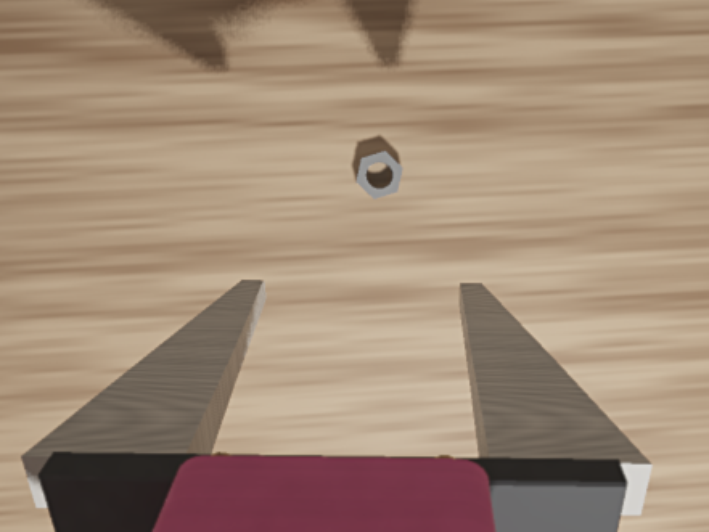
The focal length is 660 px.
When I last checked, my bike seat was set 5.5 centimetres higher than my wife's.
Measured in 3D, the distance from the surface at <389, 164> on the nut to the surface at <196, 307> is 9.3 centimetres.
